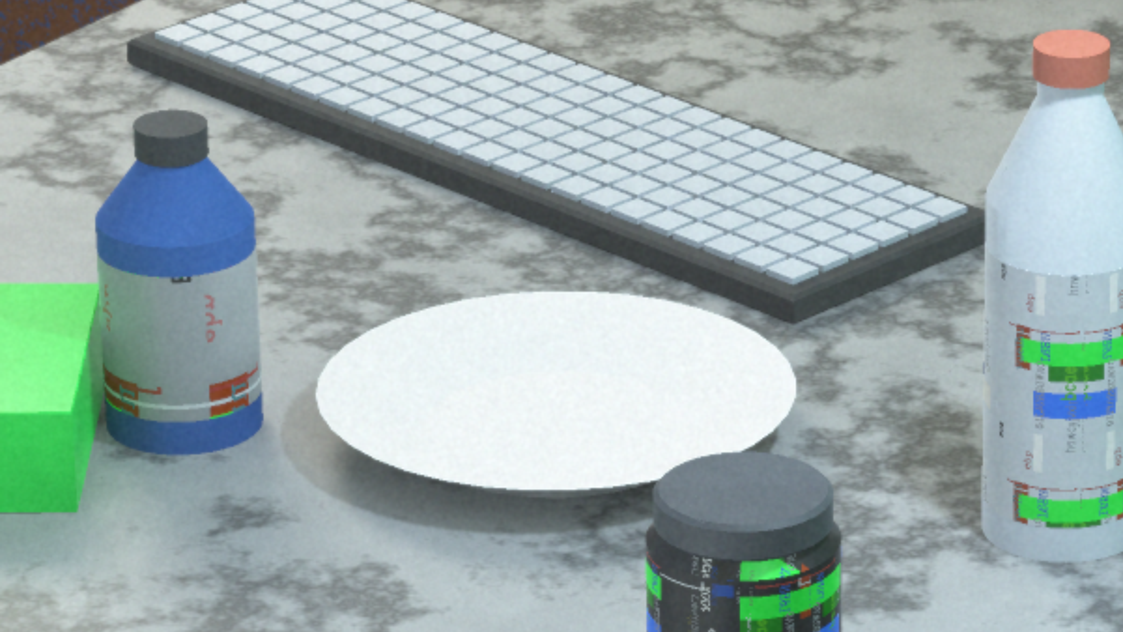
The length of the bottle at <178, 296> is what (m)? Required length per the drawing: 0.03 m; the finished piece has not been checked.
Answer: 0.14 m
